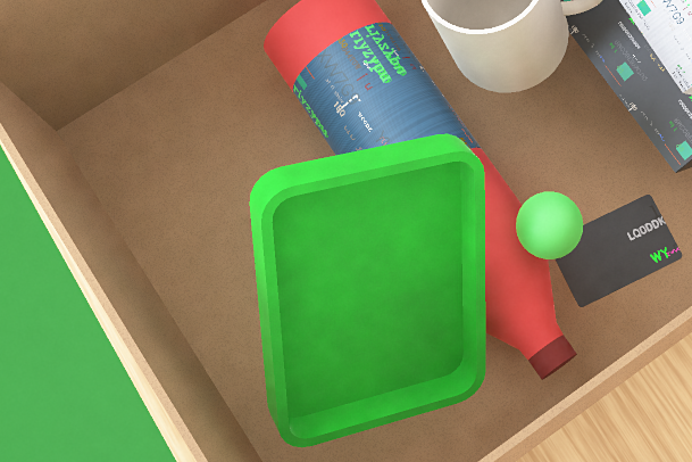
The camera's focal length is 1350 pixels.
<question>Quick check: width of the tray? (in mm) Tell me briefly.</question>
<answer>About 147 millimetres.</answer>
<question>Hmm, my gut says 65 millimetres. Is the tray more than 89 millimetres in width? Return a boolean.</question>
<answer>True</answer>
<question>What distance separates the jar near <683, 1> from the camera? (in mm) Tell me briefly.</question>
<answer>About 844 millimetres.</answer>
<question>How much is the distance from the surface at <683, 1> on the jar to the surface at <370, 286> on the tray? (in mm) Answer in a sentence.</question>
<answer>It's about 270 millimetres.</answer>
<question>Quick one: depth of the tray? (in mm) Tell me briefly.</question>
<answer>871 millimetres from the camera.</answer>
